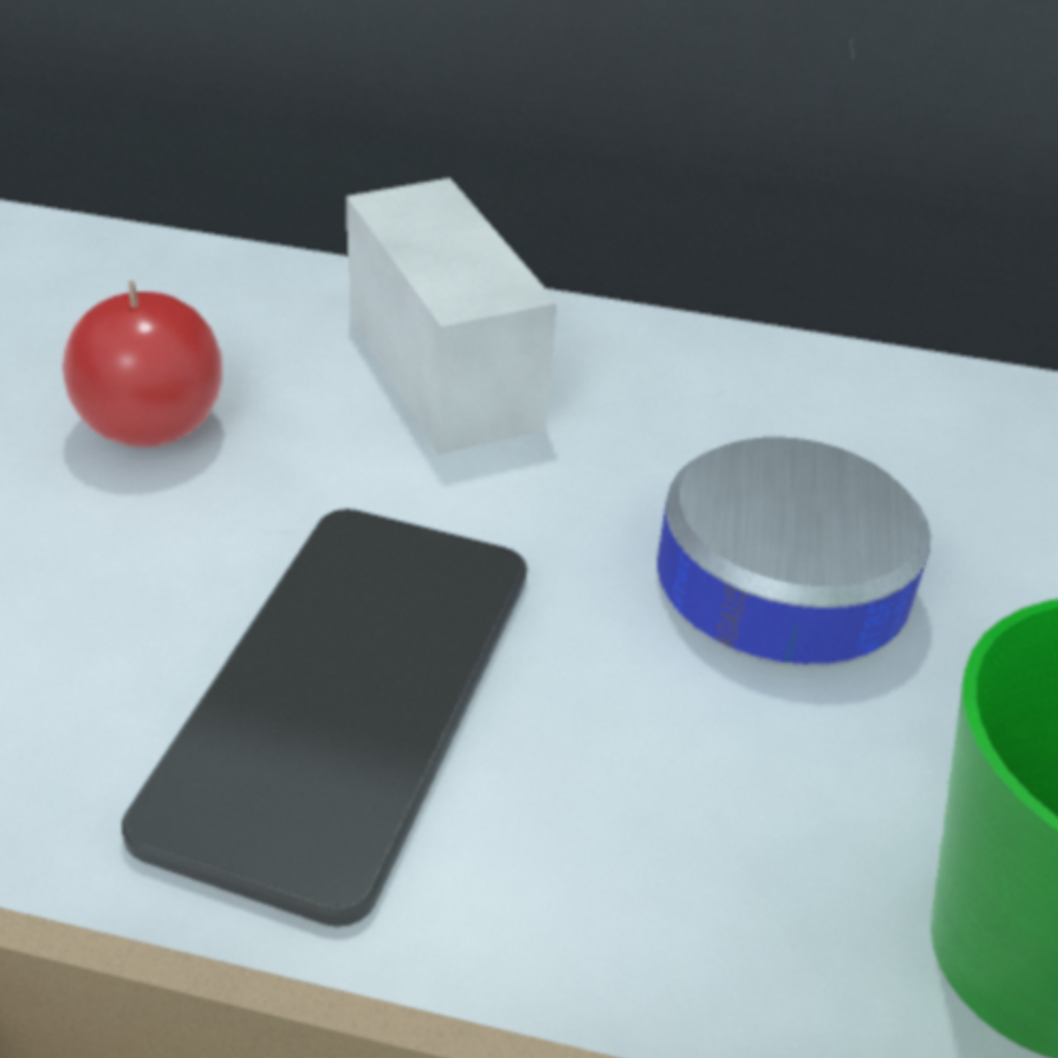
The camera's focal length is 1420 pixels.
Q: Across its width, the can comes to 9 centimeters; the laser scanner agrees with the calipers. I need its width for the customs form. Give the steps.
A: True size = 9.0 cm (your figure)
There's nothing to calculate: the width is 9.0 cm.
